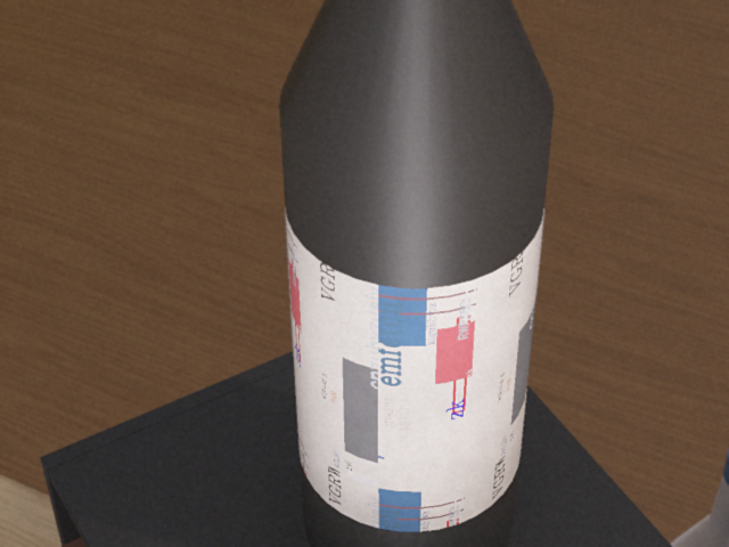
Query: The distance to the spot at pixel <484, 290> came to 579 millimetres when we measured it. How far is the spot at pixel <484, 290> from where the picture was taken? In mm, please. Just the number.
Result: 579
